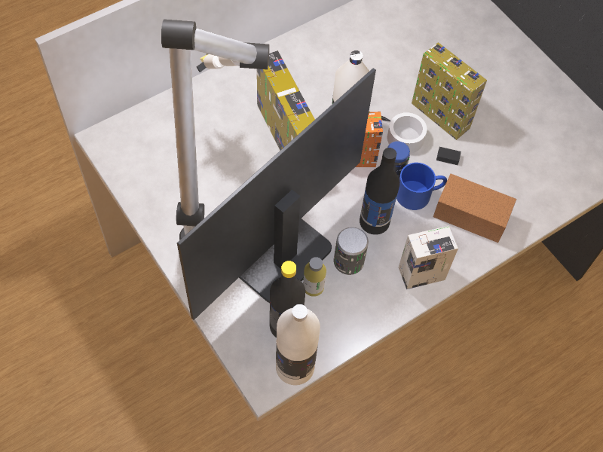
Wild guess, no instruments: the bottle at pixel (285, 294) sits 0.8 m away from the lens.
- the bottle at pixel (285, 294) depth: 1.8 m
